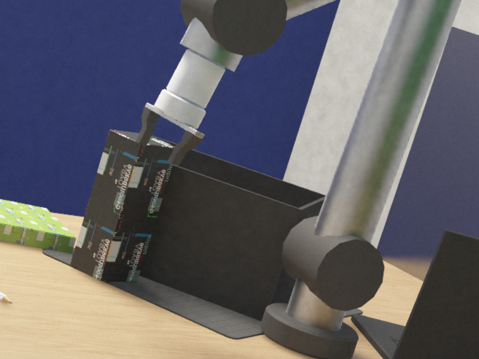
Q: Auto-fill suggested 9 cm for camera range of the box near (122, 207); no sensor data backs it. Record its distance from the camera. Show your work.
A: Physical size ~ 19.8 cm
Endpoints: (102, 281), (141, 145)
Size in the image = sqrt((141 - 102)**2 + (281 - 145)**2) = 141 px
Focal length ~ 1550 px
Depth = focal length * physical size / size in the image = 1550 * 19.8 / 141 = 217.7 cm
